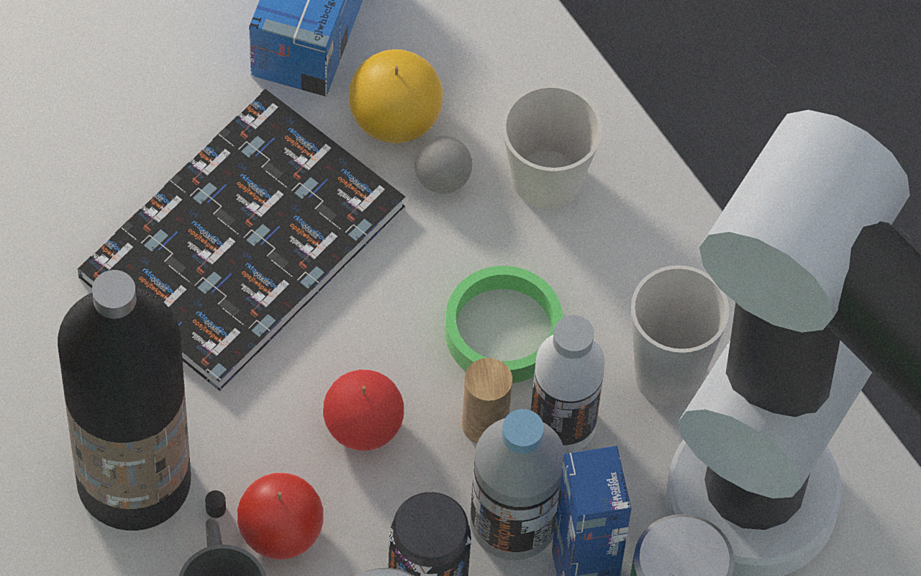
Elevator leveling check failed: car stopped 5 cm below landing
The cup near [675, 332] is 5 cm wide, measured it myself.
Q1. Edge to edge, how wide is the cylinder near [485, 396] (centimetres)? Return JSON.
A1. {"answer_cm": 3}

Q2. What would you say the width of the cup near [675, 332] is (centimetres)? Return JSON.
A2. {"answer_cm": 5}

